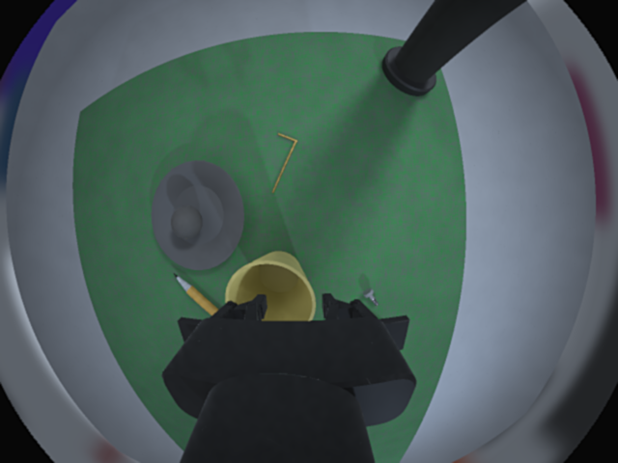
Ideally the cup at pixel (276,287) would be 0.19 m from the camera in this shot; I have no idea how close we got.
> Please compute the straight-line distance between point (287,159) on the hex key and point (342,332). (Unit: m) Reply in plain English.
As the crow flies, point (287,159) on the hex key to point (342,332) is 0.224 m.
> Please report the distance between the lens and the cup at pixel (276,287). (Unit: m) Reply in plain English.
Seen from the camera, the cup at pixel (276,287) lies at a depth of 0.278 m.
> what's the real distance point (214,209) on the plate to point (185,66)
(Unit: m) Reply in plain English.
Measured in 3D, the distance from point (214,209) on the plate to point (185,66) is 0.255 m.
